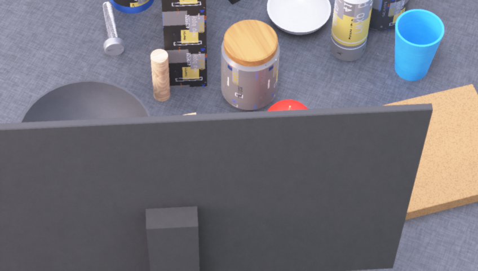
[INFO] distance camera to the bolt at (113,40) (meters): 1.7
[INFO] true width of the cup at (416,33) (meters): 0.06
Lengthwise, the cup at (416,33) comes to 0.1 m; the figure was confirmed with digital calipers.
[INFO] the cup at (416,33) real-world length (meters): 0.1
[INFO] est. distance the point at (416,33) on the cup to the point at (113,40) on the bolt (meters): 0.43
